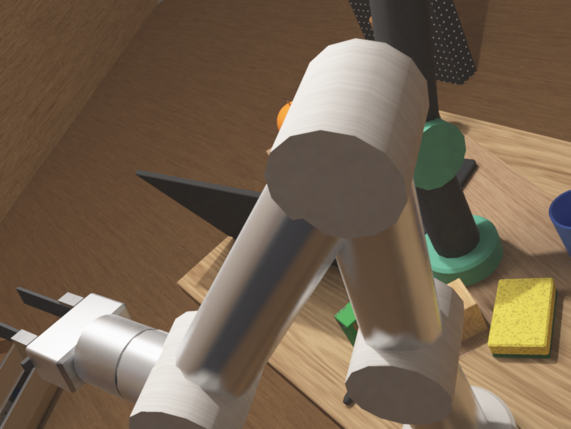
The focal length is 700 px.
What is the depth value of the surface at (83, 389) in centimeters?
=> 245.9 centimeters.
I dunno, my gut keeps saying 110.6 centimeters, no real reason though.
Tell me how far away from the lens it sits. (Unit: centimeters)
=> 245.9 centimeters.
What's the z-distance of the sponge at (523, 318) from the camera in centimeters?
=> 78.2 centimeters.
